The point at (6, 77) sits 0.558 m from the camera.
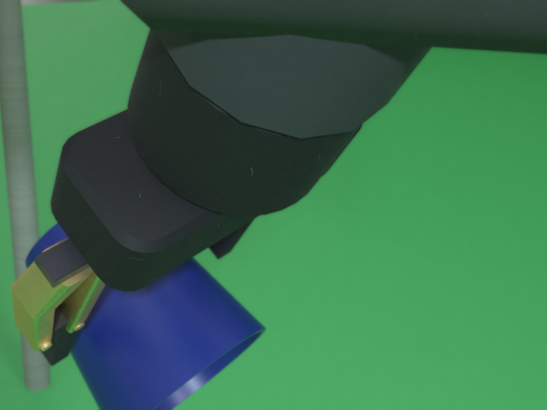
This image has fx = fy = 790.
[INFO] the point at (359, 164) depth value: 1.274 m
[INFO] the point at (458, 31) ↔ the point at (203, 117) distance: 0.058 m
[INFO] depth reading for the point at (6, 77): 0.558 m
